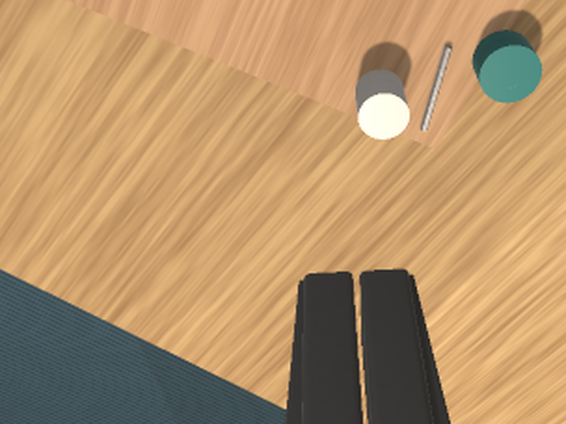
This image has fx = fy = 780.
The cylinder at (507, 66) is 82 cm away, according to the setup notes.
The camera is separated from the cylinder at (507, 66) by 82 cm.
